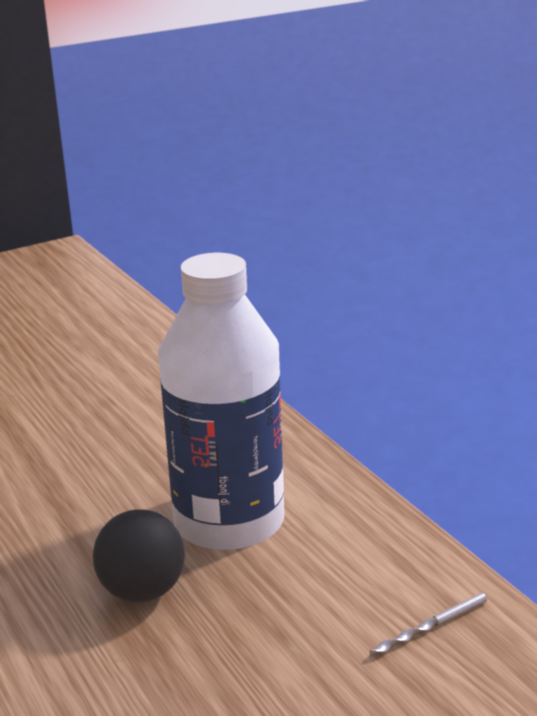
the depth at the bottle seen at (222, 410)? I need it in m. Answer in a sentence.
It's 0.514 m away.
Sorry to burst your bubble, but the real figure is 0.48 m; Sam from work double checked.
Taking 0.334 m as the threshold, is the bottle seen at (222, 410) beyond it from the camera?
yes
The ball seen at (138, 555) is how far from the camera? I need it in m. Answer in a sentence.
The depth is 0.462 m.
